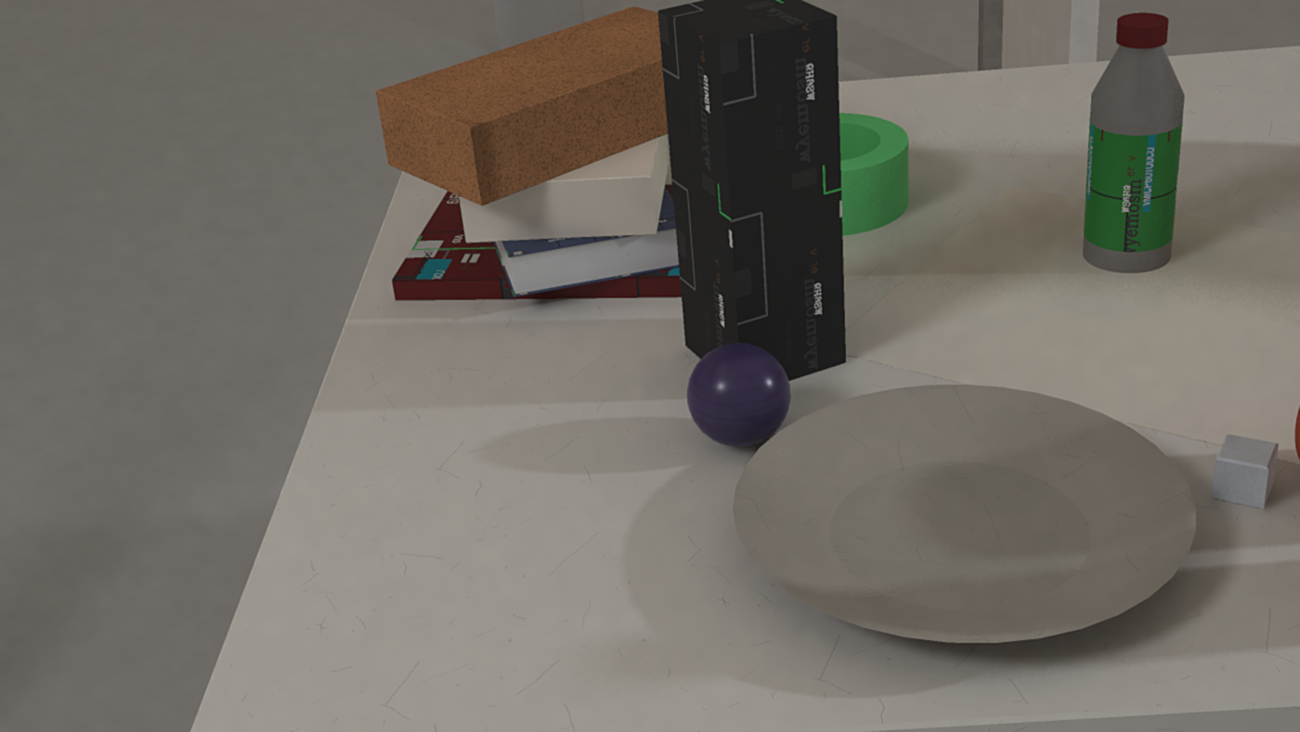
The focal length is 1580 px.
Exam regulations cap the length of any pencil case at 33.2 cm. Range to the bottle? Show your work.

Actual size ≈ 5.4 cm
Edges: (1088, 139), (1179, 145)
Apparent size = sqrt((1179 - 1088)^2 + (145 - 139)^2) = 91 px
Distance = focal length * actual size / apparent size = 1580 * 5.4 / 91 = 93.8 cm
